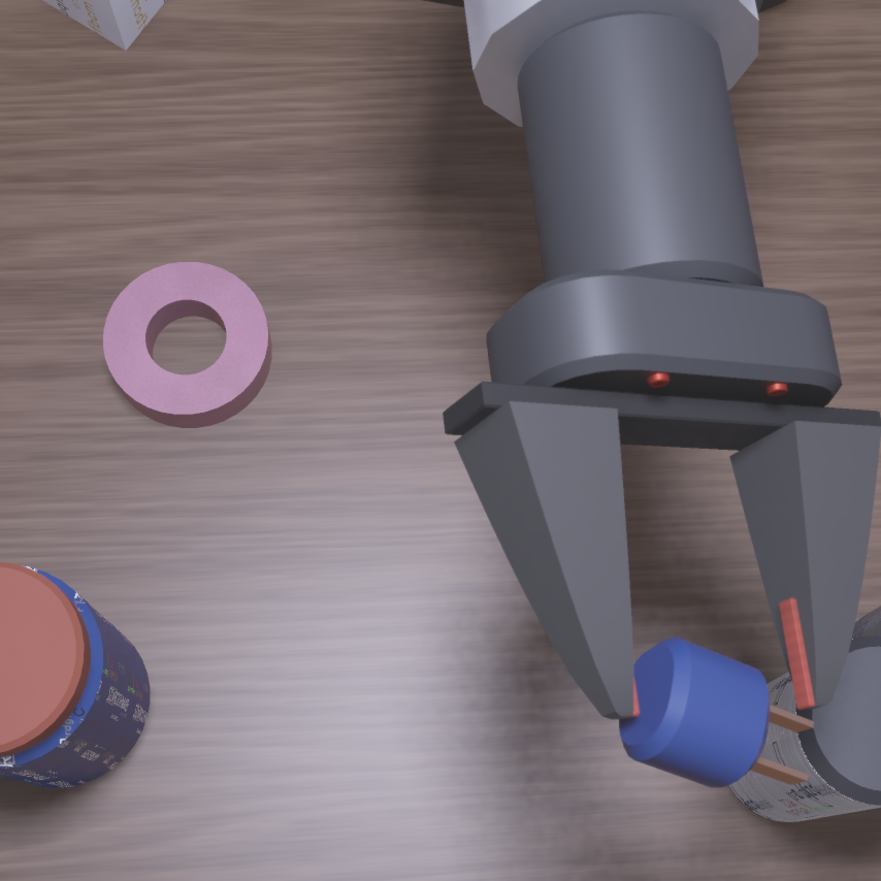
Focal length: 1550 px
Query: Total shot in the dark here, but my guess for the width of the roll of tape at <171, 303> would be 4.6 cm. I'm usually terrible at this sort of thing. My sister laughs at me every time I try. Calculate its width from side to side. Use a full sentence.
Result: The true width of the roll of tape at <171, 303> is 6.4 cm.
